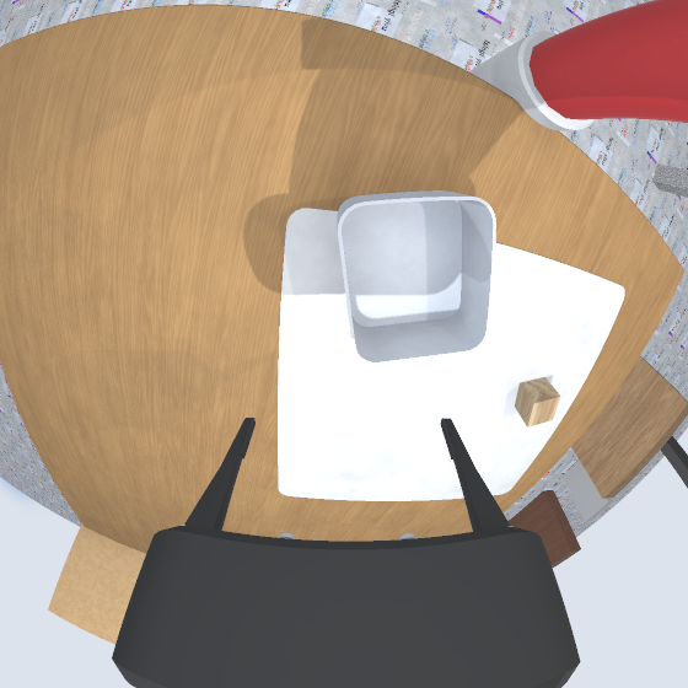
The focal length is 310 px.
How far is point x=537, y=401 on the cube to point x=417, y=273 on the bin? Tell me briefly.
Point x=537, y=401 on the cube and point x=417, y=273 on the bin are 7.4 inches apart.

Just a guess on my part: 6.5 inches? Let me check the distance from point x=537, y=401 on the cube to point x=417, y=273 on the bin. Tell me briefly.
Straight-line distance, point x=537, y=401 on the cube to point x=417, y=273 on the bin: 7.4 inches.

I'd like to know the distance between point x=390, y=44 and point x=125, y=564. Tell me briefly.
A straight line from point x=390, y=44 to point x=125, y=564 would be 43.6 inches long.

